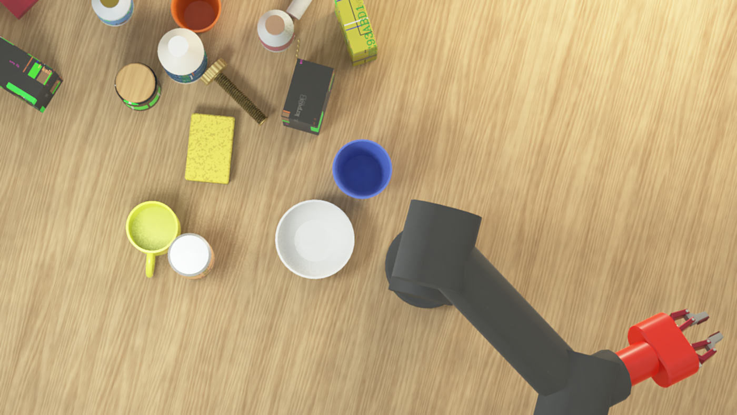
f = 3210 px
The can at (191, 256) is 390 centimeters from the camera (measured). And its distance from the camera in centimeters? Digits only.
390

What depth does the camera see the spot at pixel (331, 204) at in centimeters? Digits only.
397

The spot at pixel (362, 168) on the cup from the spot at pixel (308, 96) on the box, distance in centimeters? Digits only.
16

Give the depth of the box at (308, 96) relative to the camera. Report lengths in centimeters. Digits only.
388

